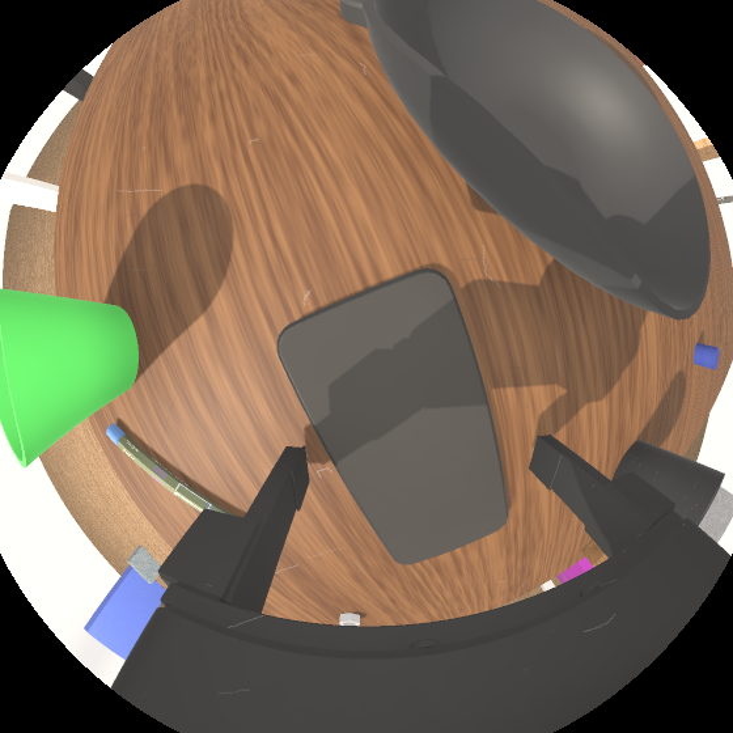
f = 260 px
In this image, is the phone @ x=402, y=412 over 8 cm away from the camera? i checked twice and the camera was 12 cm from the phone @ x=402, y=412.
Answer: yes
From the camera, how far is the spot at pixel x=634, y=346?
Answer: 12.6 cm
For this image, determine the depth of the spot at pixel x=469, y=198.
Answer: 10.9 cm
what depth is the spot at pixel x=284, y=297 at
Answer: 11.9 cm
